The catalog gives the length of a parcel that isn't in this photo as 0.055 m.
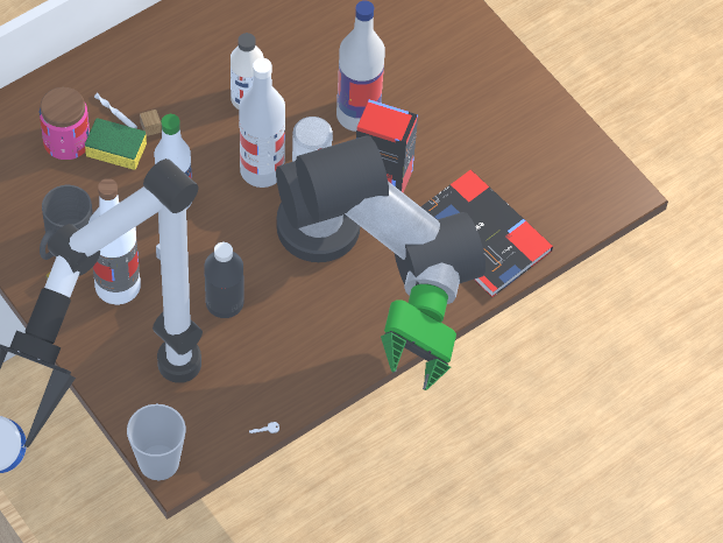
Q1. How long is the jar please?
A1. 0.13 m

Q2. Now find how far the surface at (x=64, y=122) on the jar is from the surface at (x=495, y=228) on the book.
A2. 0.75 m

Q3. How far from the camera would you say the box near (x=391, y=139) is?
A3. 3.93 m

